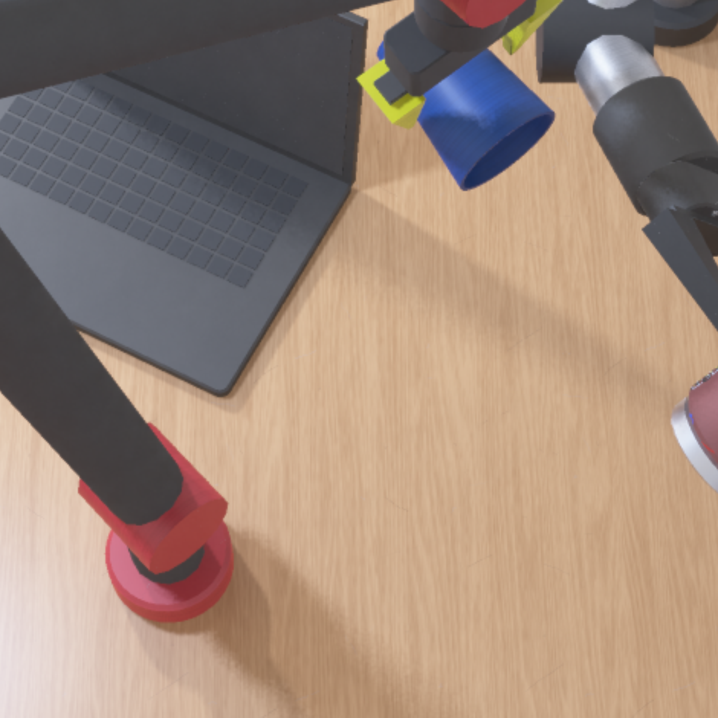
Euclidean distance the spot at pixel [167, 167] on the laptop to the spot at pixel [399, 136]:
0.2 m
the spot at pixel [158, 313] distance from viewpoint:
1.69 m
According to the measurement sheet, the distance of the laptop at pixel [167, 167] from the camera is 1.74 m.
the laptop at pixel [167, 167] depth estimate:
1.74 m
